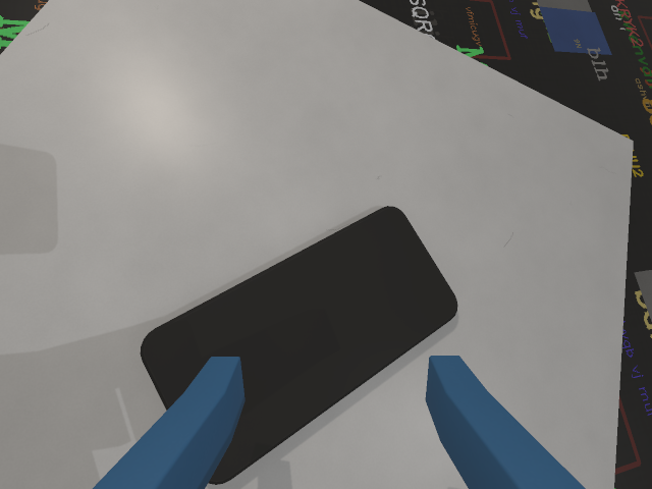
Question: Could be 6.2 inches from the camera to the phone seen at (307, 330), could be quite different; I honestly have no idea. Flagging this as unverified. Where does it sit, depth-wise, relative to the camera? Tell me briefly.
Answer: About 5.9 inches from the camera.

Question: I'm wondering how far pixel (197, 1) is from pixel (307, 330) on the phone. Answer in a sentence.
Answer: They're about 7.8 inches apart.

